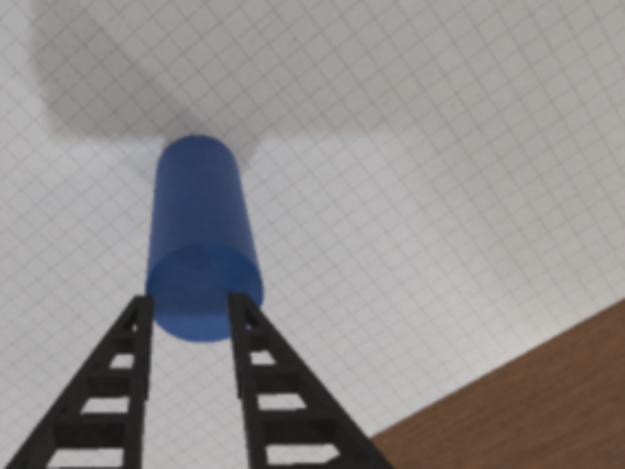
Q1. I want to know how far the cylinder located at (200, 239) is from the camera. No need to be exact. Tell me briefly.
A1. Roughly 16 cm from the viewpoint.

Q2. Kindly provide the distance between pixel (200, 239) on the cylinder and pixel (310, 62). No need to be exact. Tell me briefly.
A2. Around 10 cm, point to point.

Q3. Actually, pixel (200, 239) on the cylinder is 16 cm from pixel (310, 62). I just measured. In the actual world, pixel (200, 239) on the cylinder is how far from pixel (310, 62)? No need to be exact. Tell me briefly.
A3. From what you told me, 16 cm.

